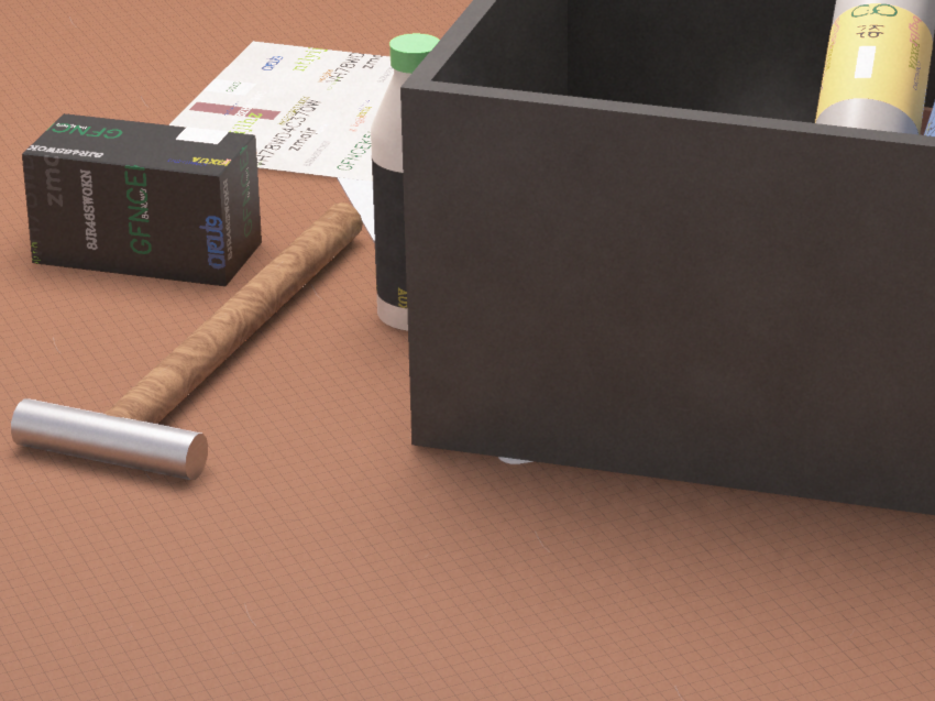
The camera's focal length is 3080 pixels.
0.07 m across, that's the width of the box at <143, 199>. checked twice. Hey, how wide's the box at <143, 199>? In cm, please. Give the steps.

Actual size ≈ 7.0 cm (as stated)
No estimate is needed, so the answer is 7.0 cm.
